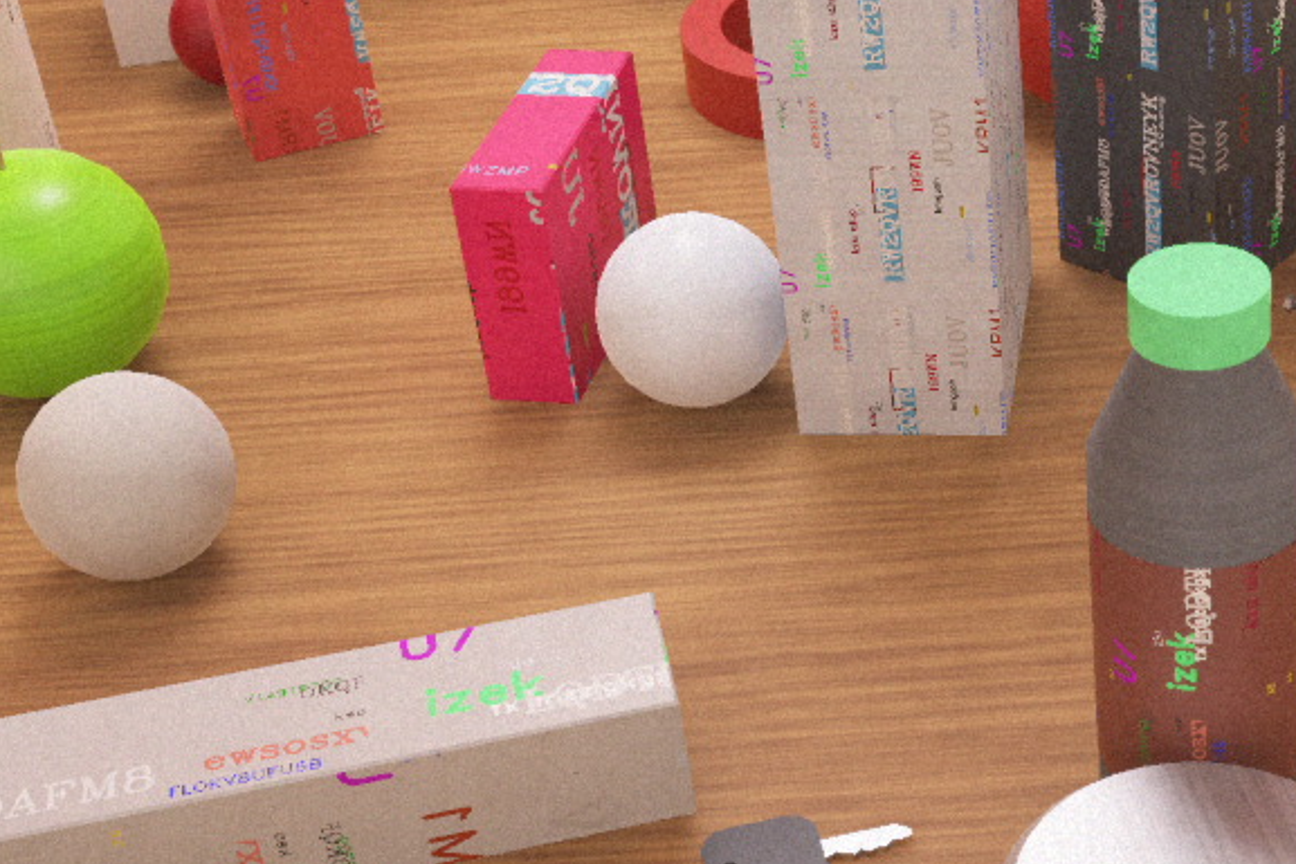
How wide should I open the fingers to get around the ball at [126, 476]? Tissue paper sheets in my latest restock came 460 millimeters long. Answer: Maybe 55 millimeters.
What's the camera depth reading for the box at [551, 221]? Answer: Around 748 millimeters.
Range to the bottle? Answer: 555 millimeters, roughly.
